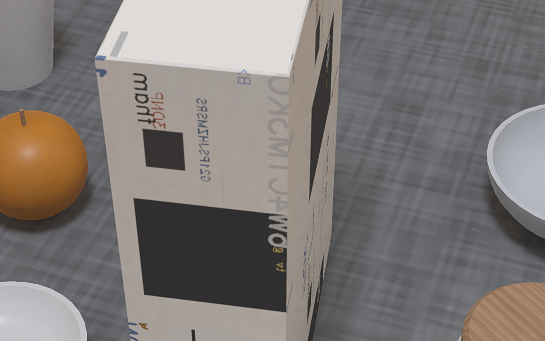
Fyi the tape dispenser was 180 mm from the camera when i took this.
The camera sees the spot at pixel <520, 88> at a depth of 716 mm.
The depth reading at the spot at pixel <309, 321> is 525 mm.
